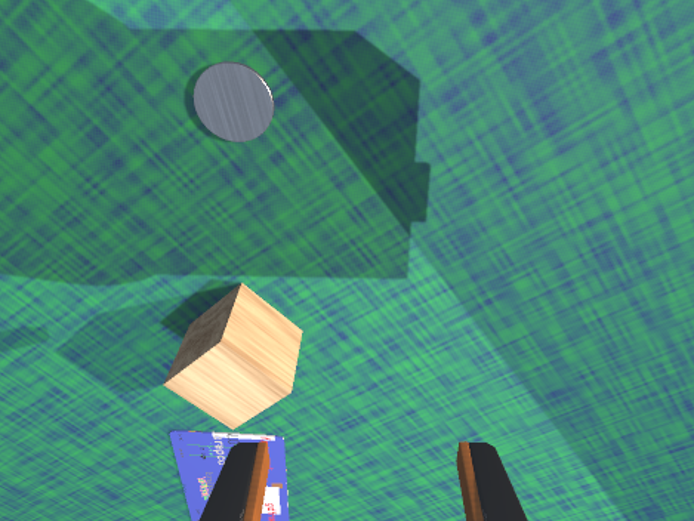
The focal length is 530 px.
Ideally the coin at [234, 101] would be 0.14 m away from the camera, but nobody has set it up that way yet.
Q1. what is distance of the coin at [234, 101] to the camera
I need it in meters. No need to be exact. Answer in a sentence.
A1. It's 0.16 m away.

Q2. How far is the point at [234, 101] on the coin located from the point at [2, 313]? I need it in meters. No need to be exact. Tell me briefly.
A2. Close to 0.14 m.

